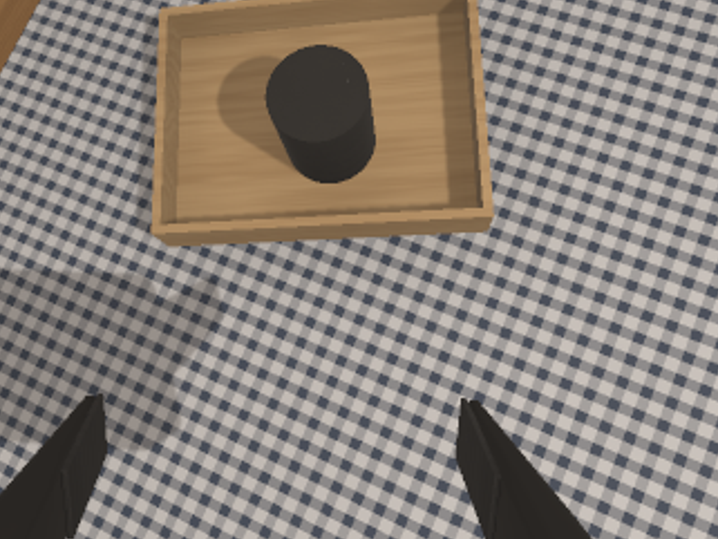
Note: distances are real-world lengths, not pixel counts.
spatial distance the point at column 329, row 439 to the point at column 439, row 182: 13 centimetres.
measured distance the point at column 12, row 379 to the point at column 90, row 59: 17 centimetres.
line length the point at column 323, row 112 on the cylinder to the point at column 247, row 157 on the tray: 7 centimetres.
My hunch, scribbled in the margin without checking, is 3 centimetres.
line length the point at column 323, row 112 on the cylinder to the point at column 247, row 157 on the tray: 7 centimetres.
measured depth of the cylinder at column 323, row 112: 29 centimetres.
